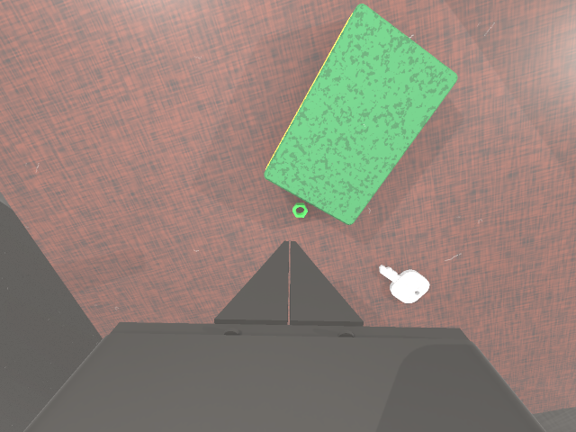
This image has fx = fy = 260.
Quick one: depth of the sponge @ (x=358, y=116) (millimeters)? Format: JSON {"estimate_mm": 149}
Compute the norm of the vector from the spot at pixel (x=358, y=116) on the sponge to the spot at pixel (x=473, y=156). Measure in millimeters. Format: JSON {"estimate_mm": 94}
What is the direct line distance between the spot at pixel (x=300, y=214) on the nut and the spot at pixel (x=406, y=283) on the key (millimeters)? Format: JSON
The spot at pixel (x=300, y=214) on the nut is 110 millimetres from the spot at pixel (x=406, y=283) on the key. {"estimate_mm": 110}
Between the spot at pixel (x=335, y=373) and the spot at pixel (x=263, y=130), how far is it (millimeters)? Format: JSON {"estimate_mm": 154}
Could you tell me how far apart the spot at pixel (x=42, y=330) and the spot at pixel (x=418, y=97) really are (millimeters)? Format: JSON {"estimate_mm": 1607}
